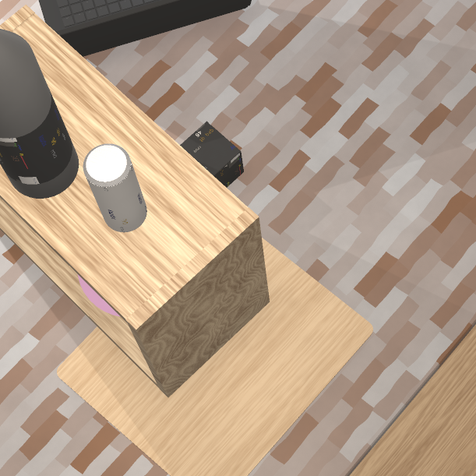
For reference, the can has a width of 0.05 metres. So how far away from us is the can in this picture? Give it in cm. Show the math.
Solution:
Physical size: about 5.0 cm (your figure)
Endpoints: (94, 195), (137, 180)
Size in the image = sqrt((137 - 94)^2 + (195 - 180)^2) = 46 px
Focal length: about 1160 px
Distance = focal length * physical size / size in the image = 1160 * 5.0 / 46 = 126.1 cm
